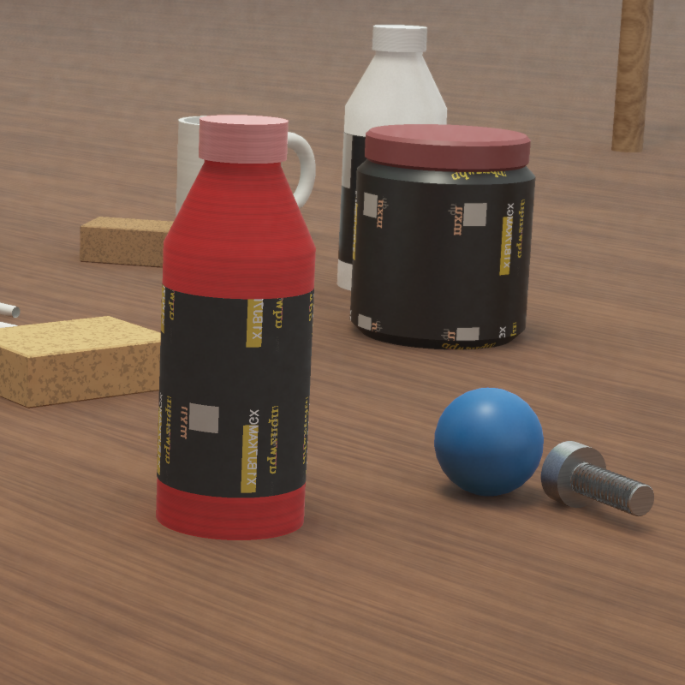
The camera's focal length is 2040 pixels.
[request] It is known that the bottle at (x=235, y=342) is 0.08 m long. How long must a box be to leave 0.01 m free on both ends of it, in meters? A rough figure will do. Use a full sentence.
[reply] That would be 0.1 m.
